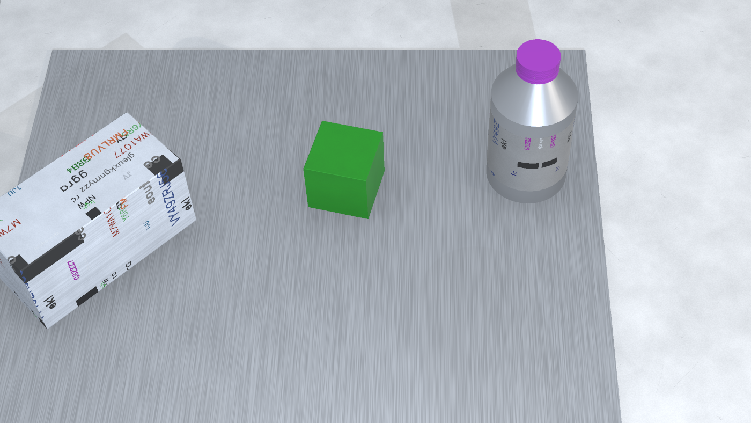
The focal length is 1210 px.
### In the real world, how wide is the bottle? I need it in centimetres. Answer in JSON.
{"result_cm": 5.9}

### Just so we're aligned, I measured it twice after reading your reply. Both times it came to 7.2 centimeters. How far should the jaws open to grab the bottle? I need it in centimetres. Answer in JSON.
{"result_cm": 7.2}

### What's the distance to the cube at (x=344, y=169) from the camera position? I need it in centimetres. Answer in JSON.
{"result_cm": 106.4}

